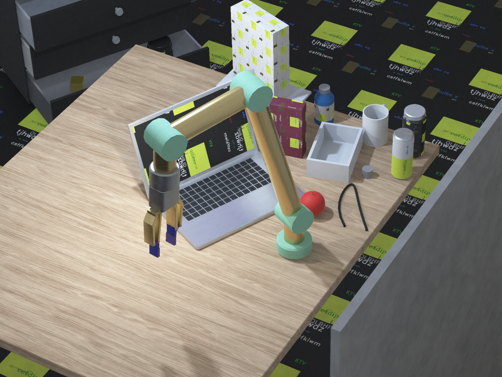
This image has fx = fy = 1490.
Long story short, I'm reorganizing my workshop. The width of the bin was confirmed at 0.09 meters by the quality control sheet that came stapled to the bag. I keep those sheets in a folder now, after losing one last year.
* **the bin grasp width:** 0.09 meters
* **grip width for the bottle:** 0.04 meters
